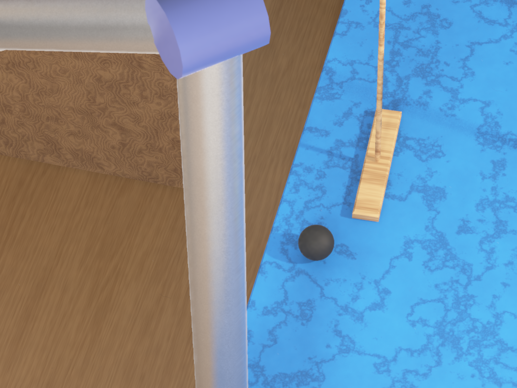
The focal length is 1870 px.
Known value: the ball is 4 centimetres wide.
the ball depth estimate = 211 centimetres
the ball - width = 4 centimetres
